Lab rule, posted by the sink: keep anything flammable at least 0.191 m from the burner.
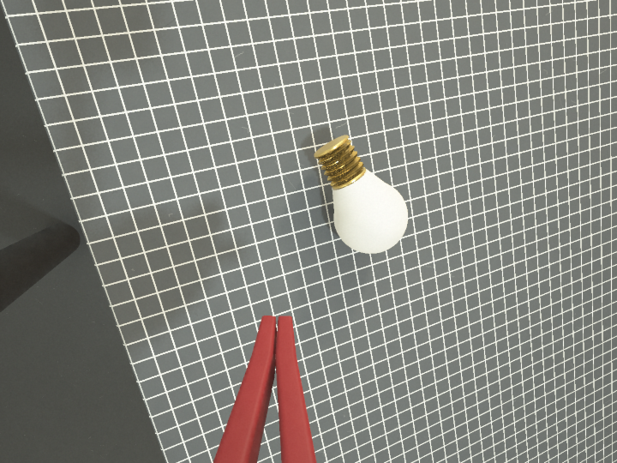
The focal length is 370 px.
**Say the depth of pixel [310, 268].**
0.275 m

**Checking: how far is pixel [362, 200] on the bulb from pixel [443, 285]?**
0.134 m

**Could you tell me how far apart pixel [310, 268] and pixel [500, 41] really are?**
0.233 m

